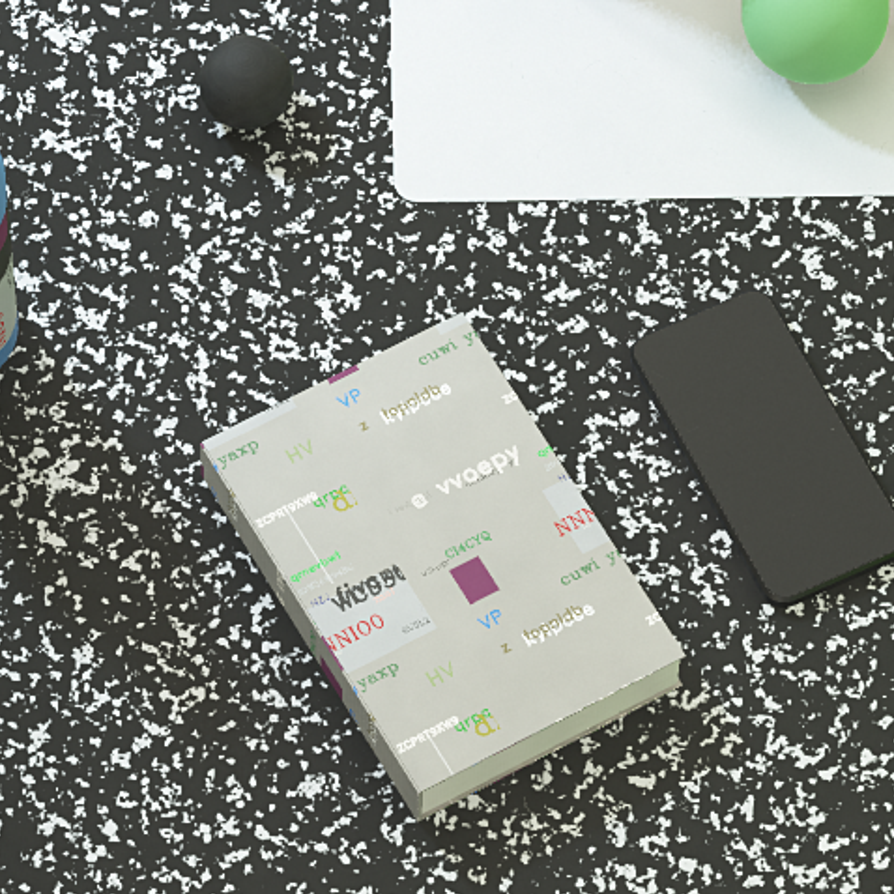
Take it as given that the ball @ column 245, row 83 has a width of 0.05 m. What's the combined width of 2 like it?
0.1 m
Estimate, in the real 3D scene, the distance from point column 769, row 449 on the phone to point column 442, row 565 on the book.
0.19 m
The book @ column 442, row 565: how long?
0.23 m
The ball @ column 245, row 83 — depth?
3.59 m
